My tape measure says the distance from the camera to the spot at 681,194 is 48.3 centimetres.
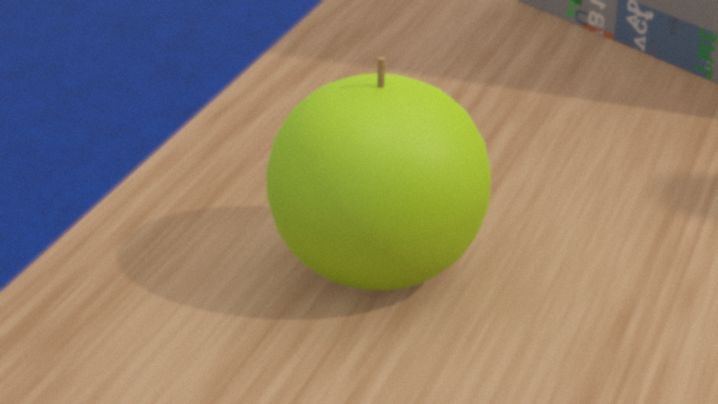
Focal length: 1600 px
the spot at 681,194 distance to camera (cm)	48.3
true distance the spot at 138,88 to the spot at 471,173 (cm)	195.1
